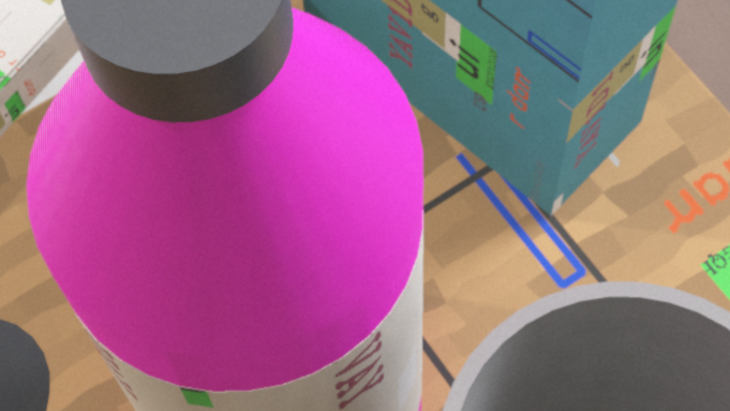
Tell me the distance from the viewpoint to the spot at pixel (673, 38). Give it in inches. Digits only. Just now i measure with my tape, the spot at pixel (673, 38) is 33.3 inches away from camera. 33.3
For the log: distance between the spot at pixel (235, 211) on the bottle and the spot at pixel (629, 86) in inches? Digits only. 5
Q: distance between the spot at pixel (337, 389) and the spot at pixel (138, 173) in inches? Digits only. 2
